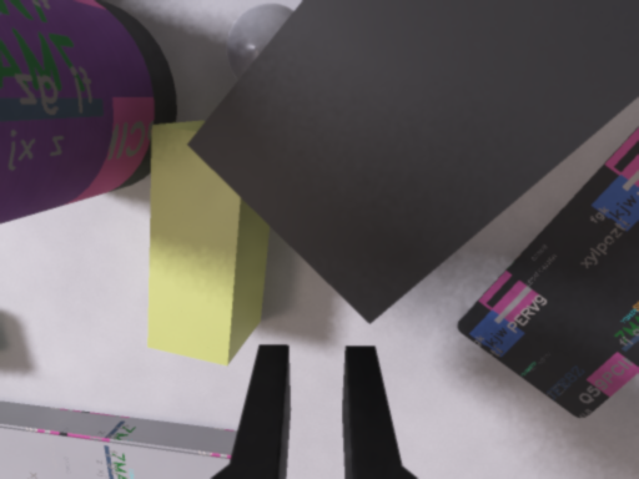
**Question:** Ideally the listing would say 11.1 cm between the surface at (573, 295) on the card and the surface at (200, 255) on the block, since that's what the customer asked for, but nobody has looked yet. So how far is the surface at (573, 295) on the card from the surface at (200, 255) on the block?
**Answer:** About 11.7 cm.

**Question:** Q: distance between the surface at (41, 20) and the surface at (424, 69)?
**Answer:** About 9 cm.

